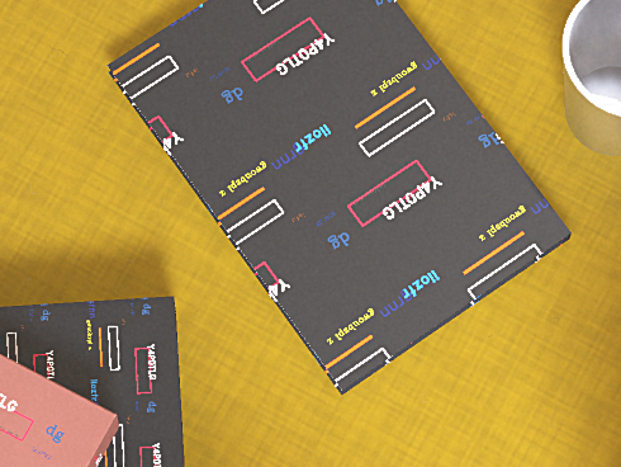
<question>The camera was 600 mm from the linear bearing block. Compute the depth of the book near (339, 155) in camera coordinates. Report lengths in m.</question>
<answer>1.49 m</answer>
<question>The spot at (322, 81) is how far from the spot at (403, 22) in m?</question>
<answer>0.06 m</answer>
